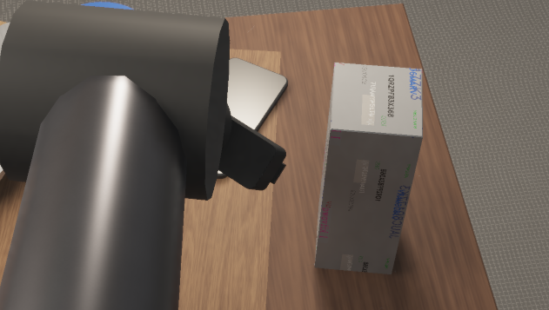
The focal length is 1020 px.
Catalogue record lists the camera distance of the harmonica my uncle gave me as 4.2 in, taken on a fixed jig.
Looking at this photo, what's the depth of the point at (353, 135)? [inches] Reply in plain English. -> Estimated at 30.7 in.
